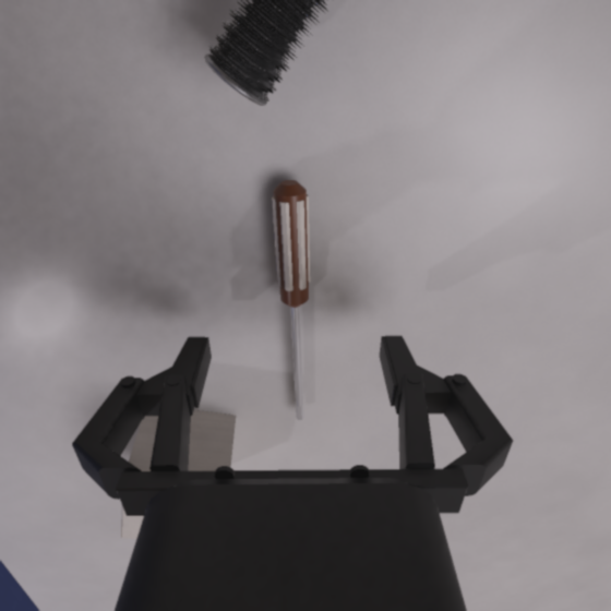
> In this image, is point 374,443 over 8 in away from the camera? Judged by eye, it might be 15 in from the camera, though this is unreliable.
Yes
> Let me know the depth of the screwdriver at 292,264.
6 in
